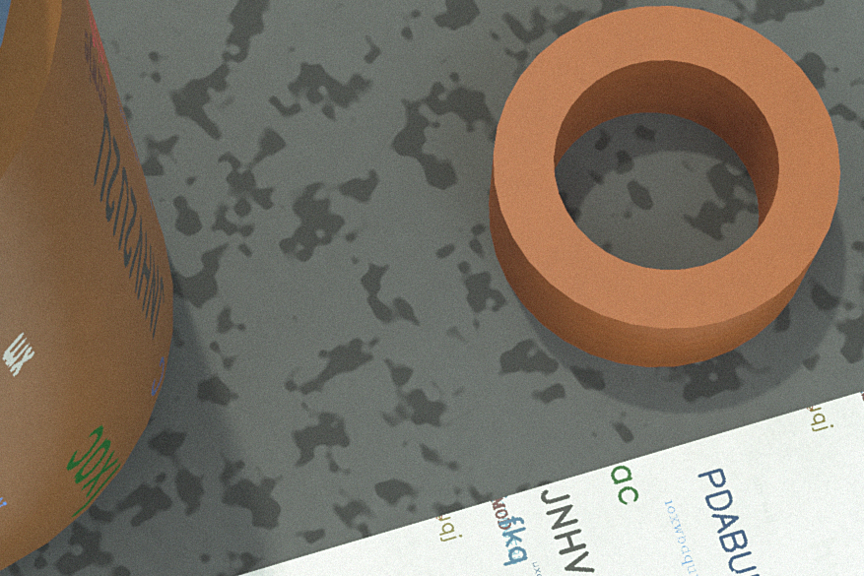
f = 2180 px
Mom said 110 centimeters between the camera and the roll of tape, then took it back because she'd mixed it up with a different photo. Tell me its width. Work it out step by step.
Distance from the camera ≈ 30.8 cm
Edge pixels: (504, 108), (811, 261)
Span in pixels = √((811 - 504)² + (261 - 108)²) = 343 px
Actual span = distance from the camera · span in pixels / focal length = 30.8 · 343 / 2180 = 4.8 cm
